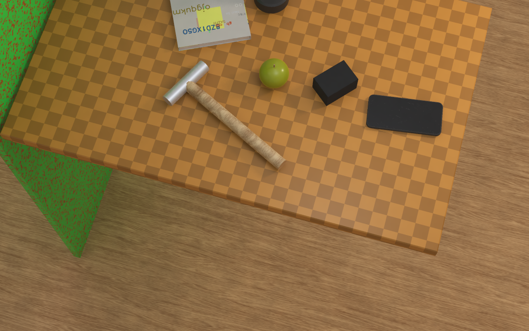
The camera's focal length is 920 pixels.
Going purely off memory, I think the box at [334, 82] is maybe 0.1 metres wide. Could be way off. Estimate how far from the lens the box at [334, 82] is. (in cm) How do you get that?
Real span: about 8.4 cm
Endpoints: (317, 93), (353, 72)
Span in the image = sqrt((353 - 317)^2 + (93 - 72)^2) = 42 px
Depth = focal length * real span / span in the image = 920 * 8.4 / 42 = 184.0 cm
